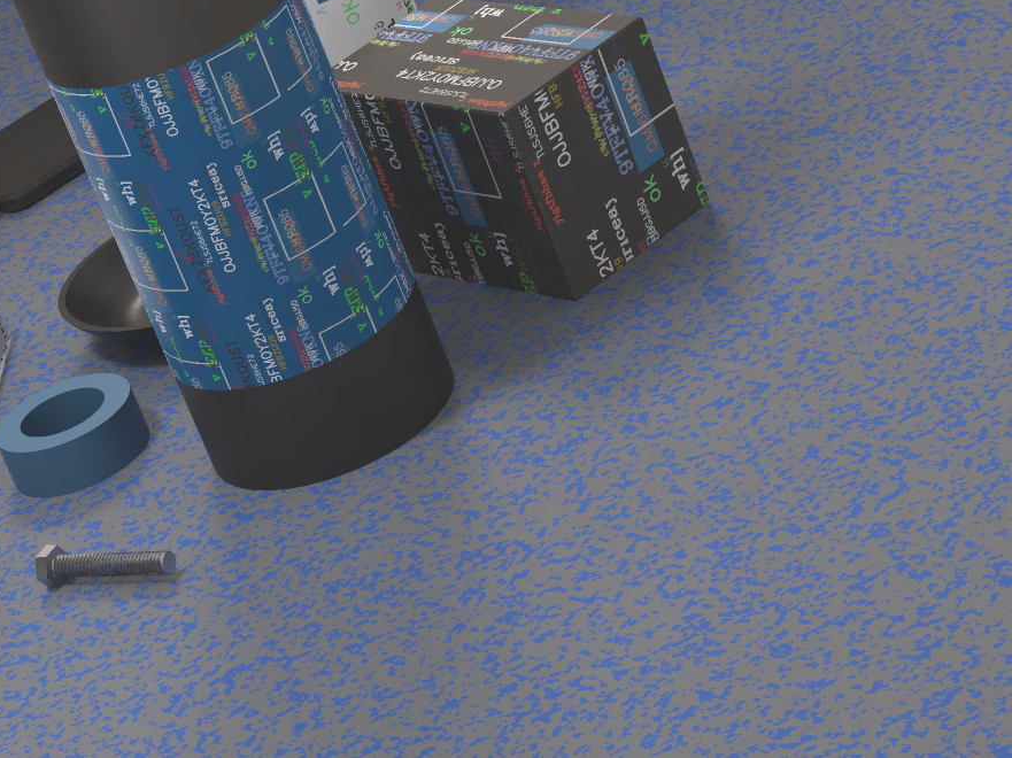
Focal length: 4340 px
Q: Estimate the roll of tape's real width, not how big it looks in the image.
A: Close to 0.05 m.
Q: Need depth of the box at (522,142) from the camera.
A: The camera is 1.47 m from the box at (522,142).
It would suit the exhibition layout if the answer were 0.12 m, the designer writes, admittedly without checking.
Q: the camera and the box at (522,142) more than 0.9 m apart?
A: yes
